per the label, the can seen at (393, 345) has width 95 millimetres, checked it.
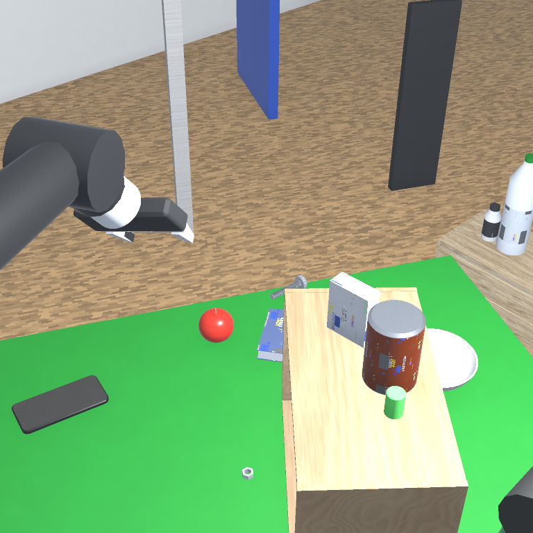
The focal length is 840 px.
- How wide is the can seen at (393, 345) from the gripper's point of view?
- 95 millimetres wide.
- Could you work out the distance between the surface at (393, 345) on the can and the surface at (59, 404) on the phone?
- It comes to 842 millimetres.
